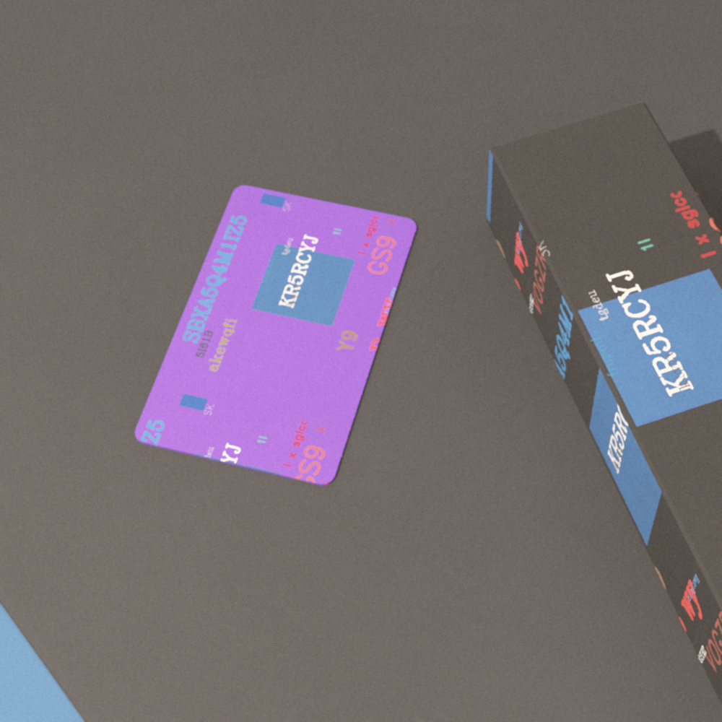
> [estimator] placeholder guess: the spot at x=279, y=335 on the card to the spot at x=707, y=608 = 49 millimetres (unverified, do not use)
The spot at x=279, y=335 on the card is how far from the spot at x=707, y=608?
136 millimetres.
